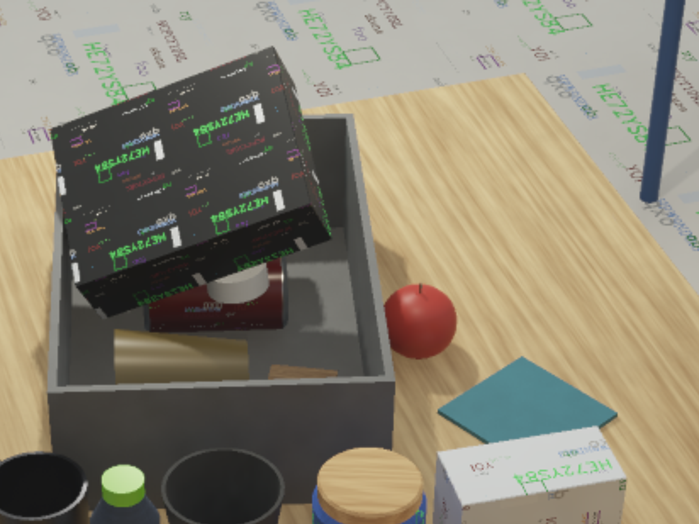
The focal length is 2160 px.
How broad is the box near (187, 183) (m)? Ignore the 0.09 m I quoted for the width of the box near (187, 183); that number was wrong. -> about 0.21 m
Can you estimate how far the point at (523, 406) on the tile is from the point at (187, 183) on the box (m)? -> about 0.33 m
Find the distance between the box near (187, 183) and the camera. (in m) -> about 1.74 m
